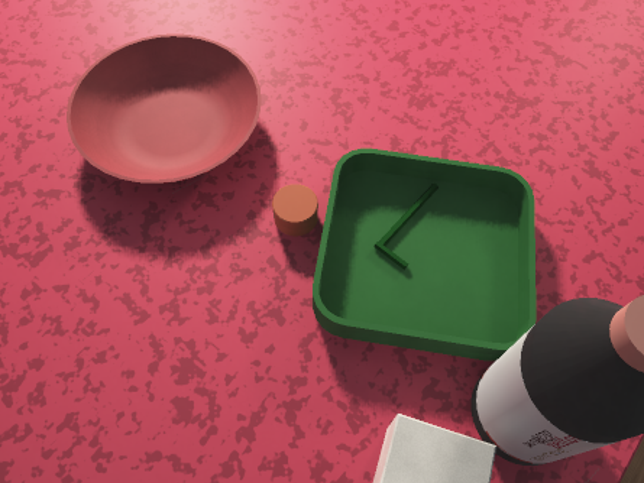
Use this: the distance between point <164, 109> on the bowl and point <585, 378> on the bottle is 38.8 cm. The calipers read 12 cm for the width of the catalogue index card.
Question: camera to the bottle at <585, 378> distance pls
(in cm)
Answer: The bottle at <585, 378> has a depth from the camera of 24.9 cm.

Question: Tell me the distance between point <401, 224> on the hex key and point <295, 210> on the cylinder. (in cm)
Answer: Taking depth into account, point <401, 224> on the hex key and point <295, 210> on the cylinder are 8.2 cm apart.

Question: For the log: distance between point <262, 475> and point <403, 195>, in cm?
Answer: The straight-line distance between point <262, 475> and point <403, 195> is 23 cm.

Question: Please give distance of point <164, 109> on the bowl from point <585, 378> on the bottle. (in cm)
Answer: Between point <164, 109> on the bowl and point <585, 378> on the bottle, the distance is 38.8 cm.

